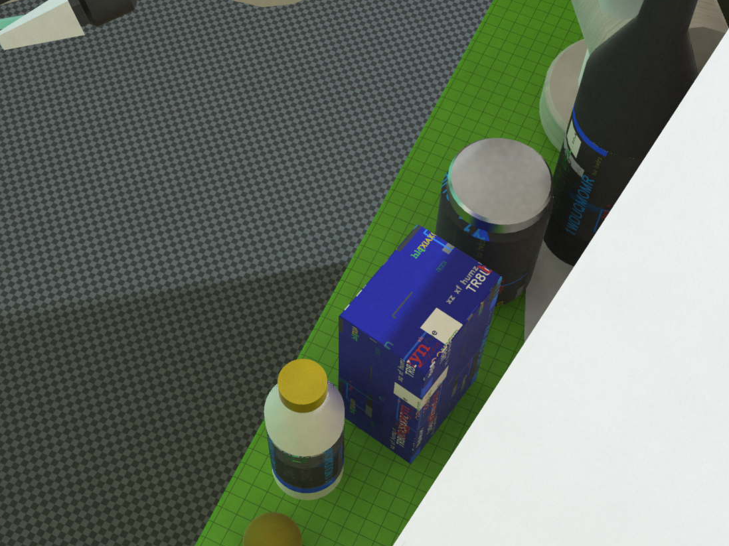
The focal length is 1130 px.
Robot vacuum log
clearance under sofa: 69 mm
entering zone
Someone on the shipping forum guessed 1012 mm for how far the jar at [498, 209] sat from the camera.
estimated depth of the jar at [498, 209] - 767 mm
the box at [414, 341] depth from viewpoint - 682 mm
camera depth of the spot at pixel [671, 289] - 539 mm
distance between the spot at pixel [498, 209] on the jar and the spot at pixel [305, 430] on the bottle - 203 mm
